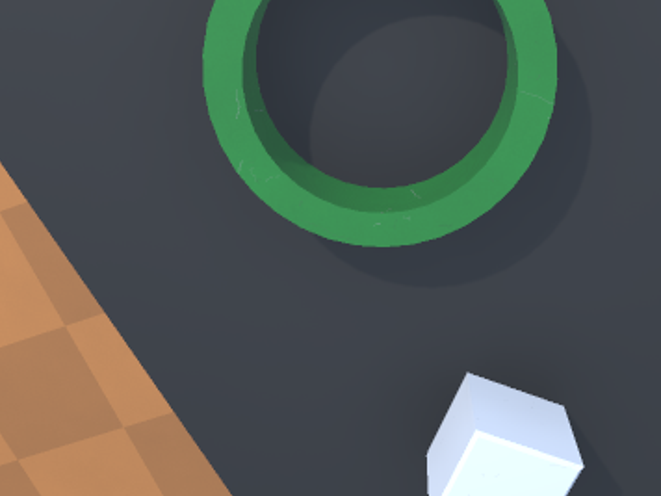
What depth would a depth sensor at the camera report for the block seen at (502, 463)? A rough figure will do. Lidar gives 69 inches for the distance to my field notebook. 10 inches.
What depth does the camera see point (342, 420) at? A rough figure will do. 12 inches.
